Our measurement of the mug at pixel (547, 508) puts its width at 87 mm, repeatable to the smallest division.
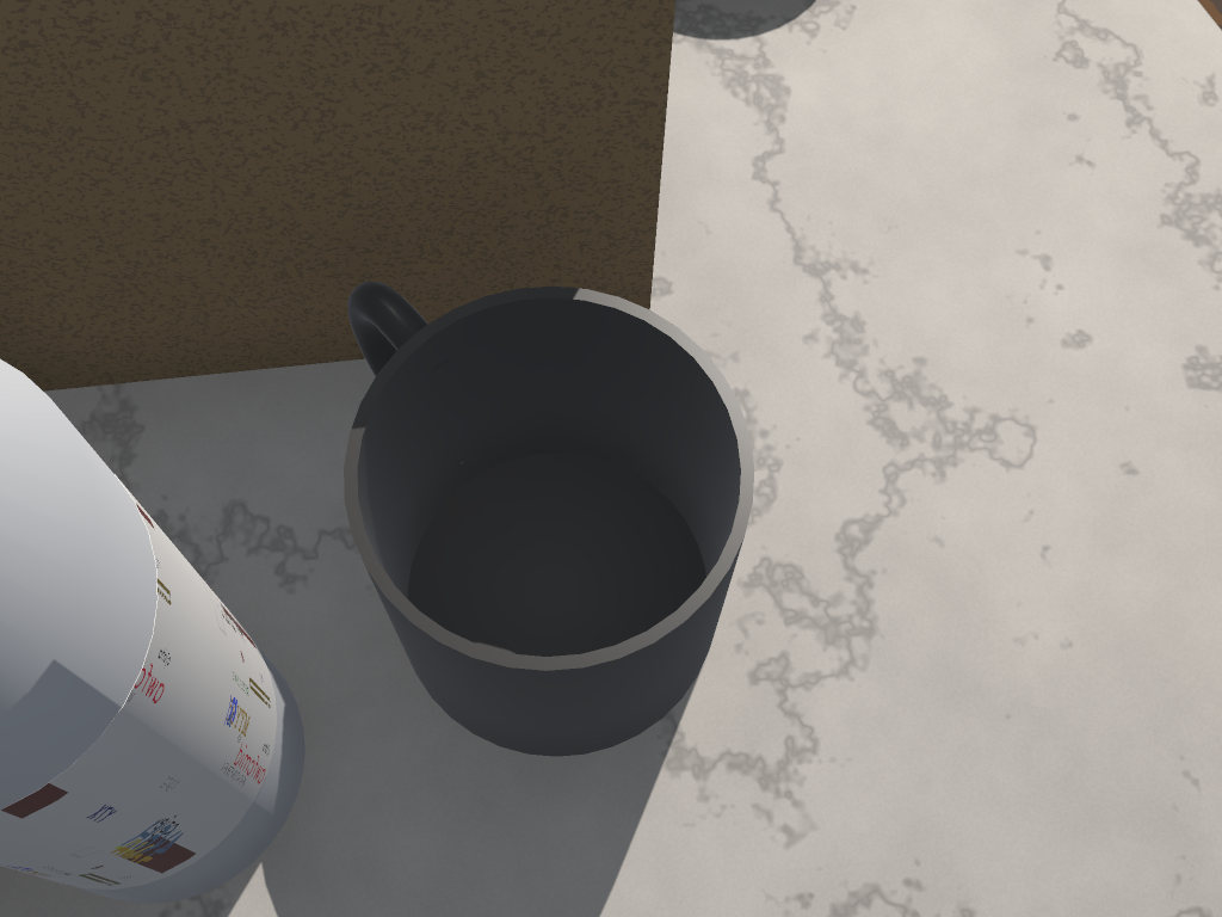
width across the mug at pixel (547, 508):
87 mm
